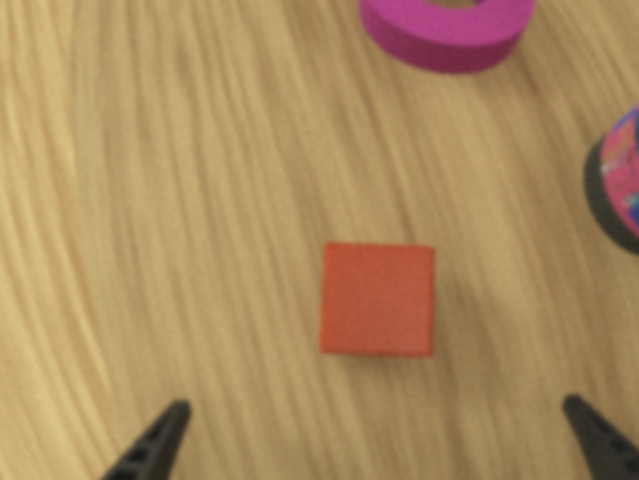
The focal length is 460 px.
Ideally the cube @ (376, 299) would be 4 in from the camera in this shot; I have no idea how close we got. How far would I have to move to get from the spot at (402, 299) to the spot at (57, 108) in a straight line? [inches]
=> 6.4 in
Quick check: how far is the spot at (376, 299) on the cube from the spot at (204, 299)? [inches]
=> 2.4 in
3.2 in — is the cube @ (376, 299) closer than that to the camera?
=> no
